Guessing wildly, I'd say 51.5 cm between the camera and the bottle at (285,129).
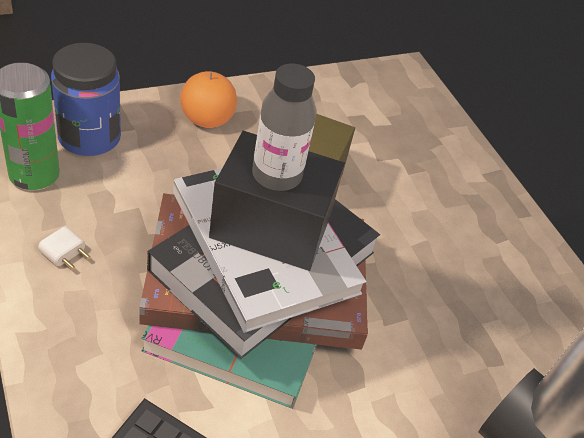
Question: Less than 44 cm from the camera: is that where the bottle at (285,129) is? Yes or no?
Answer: no

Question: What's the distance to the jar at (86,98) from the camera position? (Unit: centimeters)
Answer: 79.8 cm

